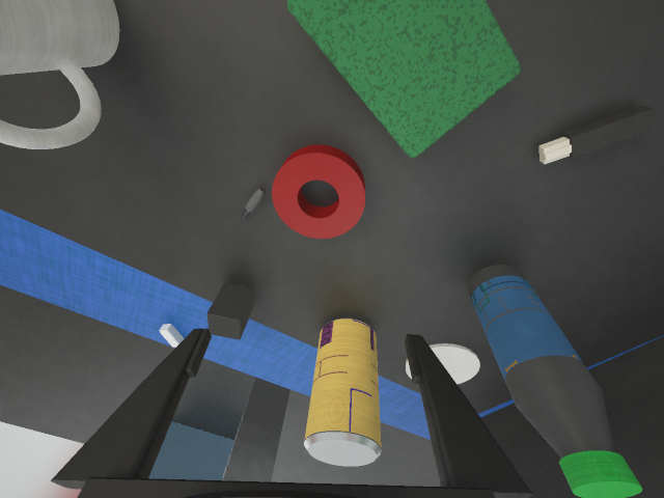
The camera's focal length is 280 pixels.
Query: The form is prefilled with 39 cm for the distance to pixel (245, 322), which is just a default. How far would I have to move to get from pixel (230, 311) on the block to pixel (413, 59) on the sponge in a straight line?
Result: around 24.8 cm
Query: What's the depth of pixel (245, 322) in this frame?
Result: around 29.6 cm
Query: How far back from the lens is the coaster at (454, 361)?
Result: around 34.3 cm
